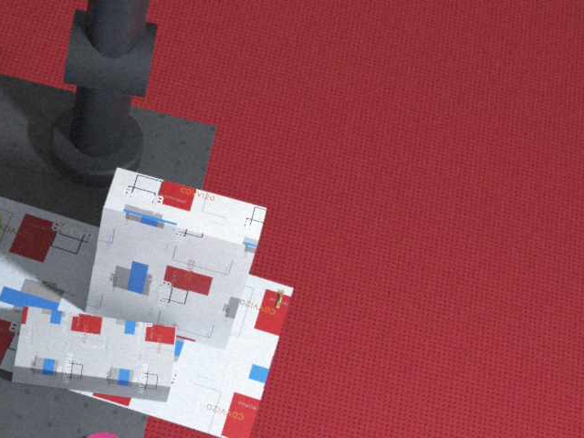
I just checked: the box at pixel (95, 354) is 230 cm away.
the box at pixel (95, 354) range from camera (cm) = 230
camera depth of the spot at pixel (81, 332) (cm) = 232
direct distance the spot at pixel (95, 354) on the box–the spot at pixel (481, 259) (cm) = 137
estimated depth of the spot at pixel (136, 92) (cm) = 236
